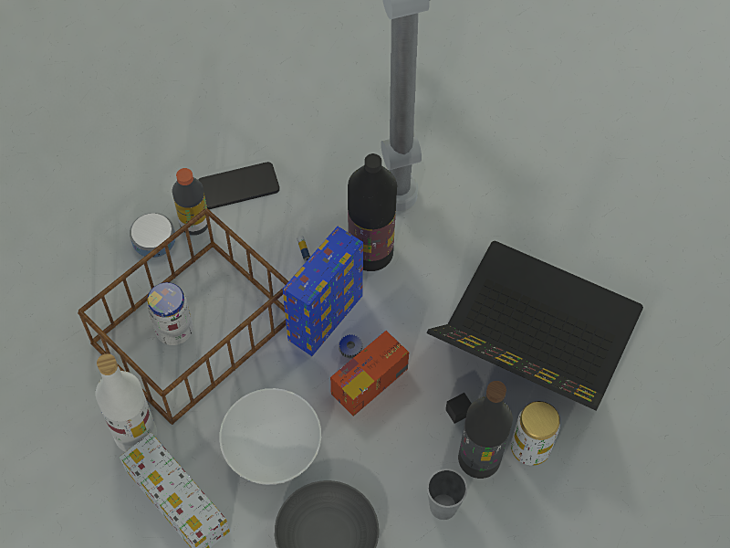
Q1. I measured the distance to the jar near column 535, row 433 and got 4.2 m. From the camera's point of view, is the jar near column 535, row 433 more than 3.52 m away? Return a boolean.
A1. True

